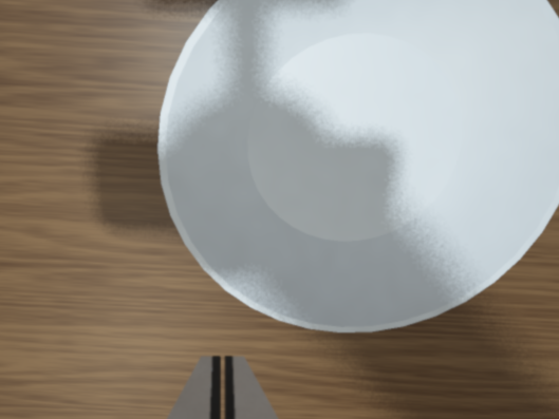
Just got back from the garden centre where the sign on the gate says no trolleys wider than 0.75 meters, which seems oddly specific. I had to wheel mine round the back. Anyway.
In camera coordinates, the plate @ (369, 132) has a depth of 0.22 meters.
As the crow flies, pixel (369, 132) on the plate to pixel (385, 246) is 0.05 meters.
